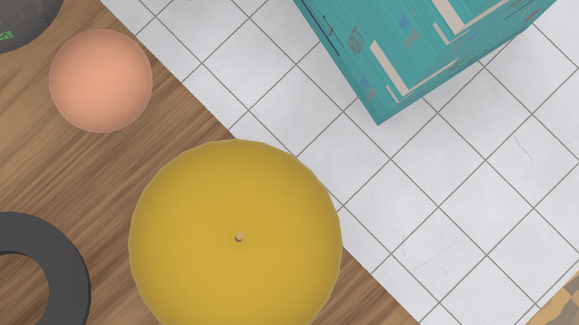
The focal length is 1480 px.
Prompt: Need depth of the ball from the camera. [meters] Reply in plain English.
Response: Measured from the camera, the ball is 0.545 m away.

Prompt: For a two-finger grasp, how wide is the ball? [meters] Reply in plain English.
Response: The width of the ball is 0.039 m.

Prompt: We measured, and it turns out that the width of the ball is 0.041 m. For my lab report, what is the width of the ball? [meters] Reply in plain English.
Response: The width of the ball is 0.041 m.

